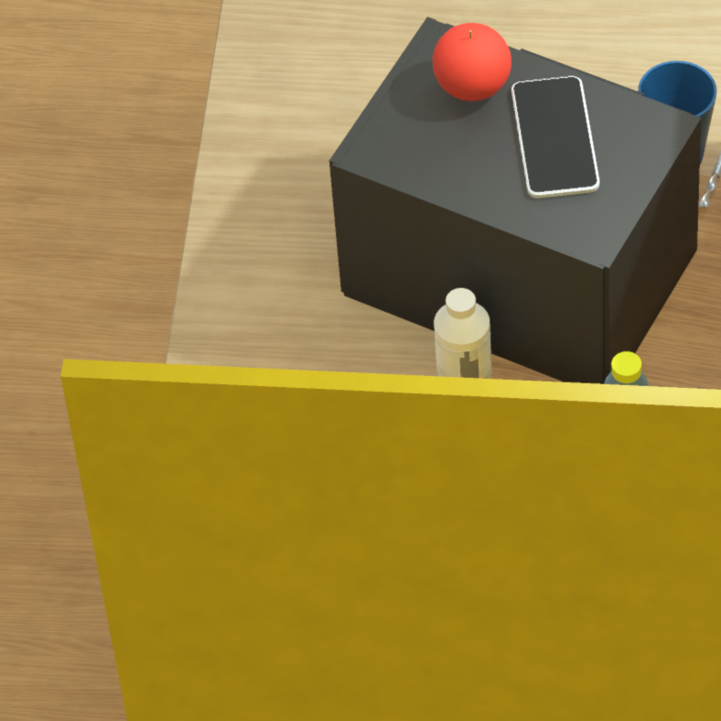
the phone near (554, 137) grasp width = 0.07 m
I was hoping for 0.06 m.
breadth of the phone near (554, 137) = 0.07 m
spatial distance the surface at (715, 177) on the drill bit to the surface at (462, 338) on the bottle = 0.39 m
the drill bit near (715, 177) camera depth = 4.21 m
